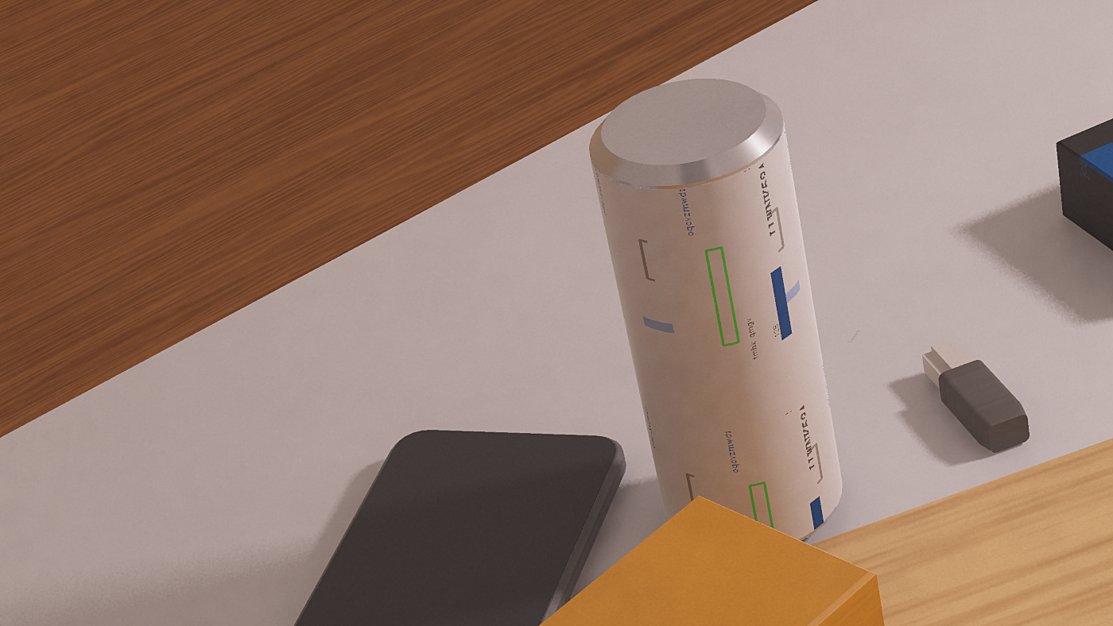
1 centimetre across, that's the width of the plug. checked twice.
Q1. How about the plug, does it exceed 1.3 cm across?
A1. no

